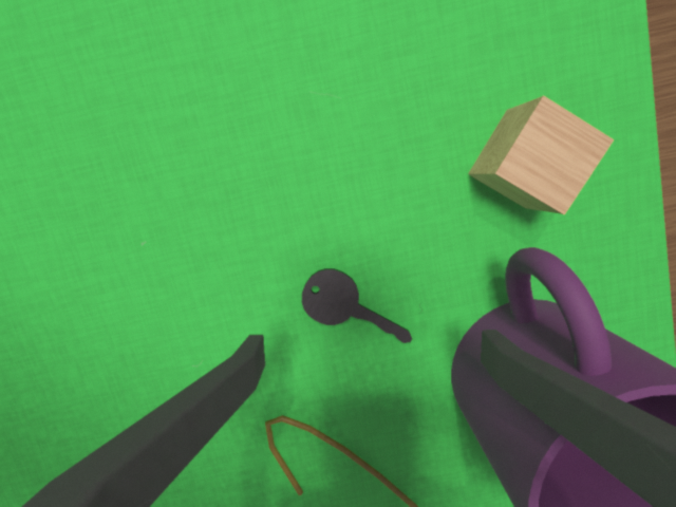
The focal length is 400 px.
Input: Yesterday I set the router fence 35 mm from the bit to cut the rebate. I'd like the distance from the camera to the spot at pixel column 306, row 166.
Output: 182 mm
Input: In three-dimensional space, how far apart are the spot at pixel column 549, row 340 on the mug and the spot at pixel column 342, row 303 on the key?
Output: 87 mm
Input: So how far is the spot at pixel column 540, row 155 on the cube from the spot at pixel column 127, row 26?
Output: 176 mm
